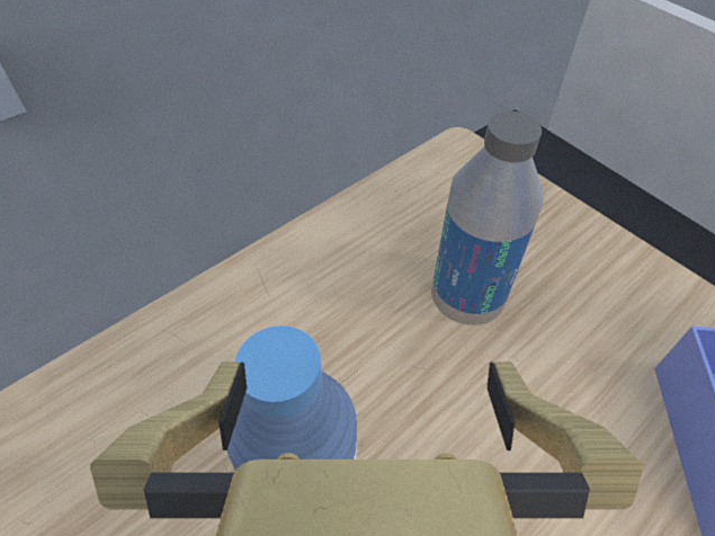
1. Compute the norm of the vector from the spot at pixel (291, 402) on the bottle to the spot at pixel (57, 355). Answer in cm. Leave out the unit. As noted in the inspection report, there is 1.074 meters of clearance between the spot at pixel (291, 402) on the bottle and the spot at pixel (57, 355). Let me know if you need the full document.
107.4
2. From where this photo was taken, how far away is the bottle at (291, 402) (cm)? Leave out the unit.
18.7
